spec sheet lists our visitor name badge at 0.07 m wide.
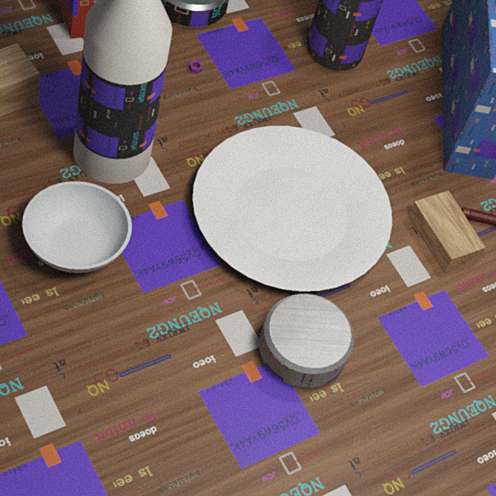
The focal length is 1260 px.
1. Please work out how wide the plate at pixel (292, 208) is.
0.2 m
